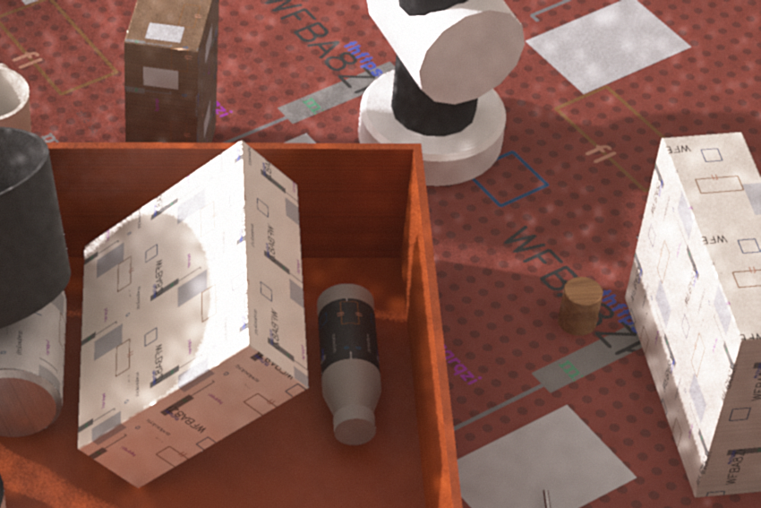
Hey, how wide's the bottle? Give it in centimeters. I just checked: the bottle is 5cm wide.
5cm
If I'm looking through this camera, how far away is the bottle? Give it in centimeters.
About 185cm
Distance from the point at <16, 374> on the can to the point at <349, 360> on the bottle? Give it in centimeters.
About 28cm
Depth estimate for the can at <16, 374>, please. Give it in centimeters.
About 180cm
